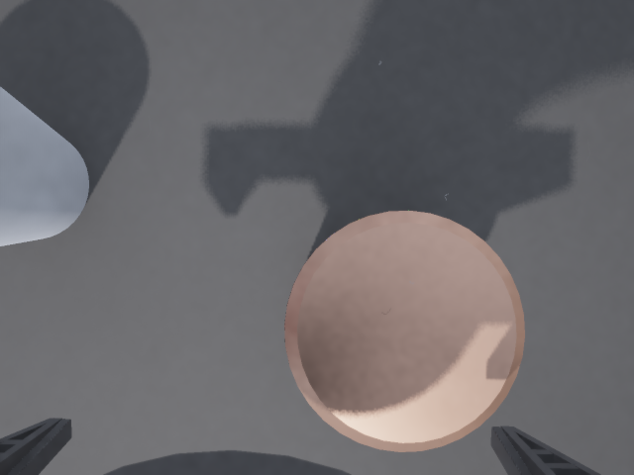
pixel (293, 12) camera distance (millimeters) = 290
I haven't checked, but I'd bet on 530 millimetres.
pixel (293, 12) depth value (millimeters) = 290
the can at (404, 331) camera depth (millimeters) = 175
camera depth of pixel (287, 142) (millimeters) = 287
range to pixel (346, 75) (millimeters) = 289
